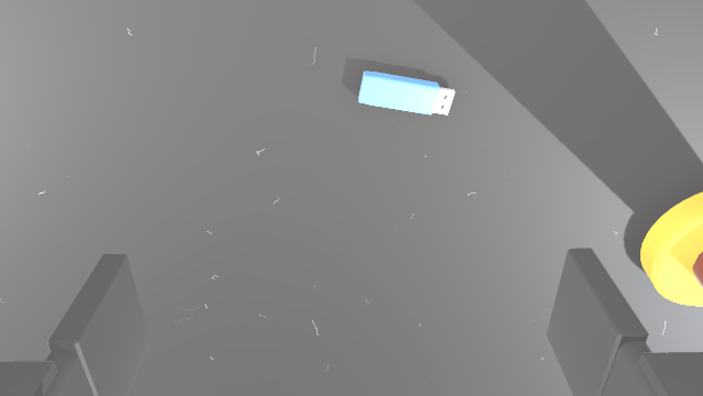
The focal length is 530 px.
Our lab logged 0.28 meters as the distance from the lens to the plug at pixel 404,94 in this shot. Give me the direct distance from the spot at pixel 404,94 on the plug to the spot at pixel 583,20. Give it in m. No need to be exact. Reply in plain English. It comes to 0.09 meters.
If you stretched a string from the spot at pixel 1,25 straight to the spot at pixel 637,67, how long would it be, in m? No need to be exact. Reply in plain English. It comes to 0.33 meters.
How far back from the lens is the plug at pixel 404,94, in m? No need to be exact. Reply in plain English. No need to estimate: it's 0.28 meters.
